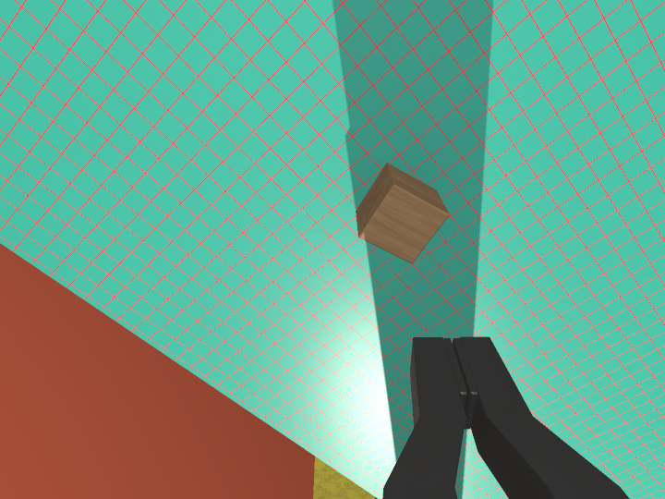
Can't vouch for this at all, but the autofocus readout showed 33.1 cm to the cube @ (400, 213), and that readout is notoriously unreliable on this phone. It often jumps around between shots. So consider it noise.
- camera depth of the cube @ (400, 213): 17.2 cm
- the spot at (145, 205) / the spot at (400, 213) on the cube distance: 11.8 cm
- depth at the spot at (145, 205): 20 cm
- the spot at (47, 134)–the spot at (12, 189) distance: 3.5 cm
